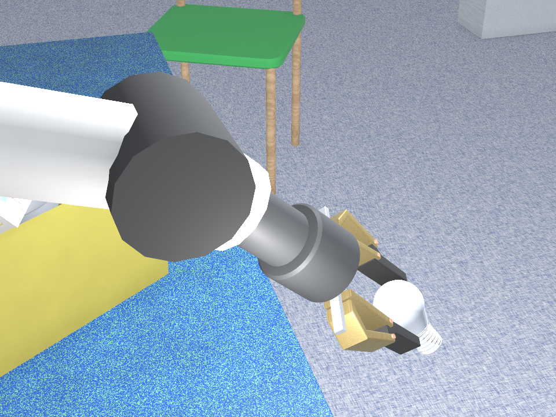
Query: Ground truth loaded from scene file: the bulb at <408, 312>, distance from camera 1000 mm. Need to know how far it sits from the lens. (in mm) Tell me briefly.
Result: Depth: 1000 mm.
